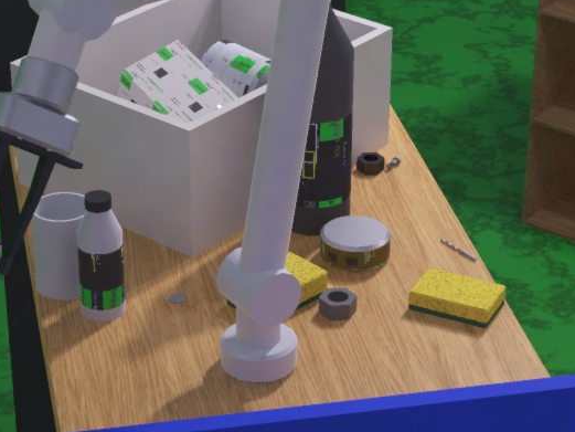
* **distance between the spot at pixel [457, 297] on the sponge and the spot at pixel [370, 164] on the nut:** 0.4 m.
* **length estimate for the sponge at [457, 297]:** 0.1 m.
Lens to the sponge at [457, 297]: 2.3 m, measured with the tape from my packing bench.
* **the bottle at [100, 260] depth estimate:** 2.2 m.
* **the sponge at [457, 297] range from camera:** 2.3 m.
